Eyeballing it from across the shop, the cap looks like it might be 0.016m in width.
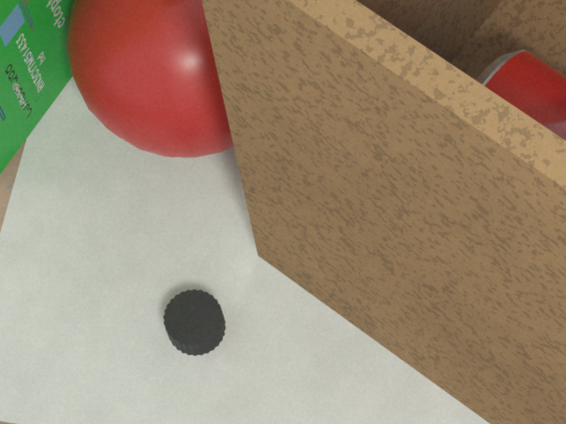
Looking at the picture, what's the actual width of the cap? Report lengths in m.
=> In reality, the cap is 0.02m wide.
